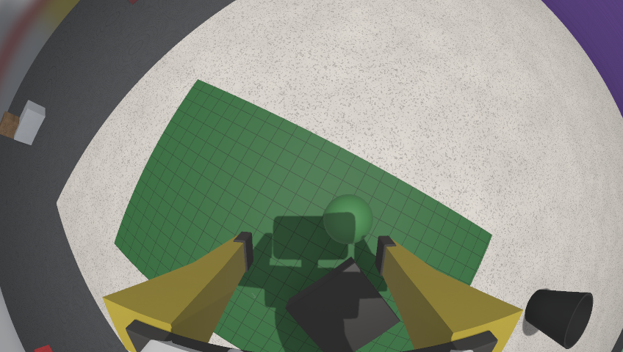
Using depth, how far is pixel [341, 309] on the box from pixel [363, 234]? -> Around 7 centimetres.
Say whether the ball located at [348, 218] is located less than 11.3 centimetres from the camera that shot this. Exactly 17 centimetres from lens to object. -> Nope.
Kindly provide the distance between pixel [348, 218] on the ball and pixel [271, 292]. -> Around 10.8 centimetres.
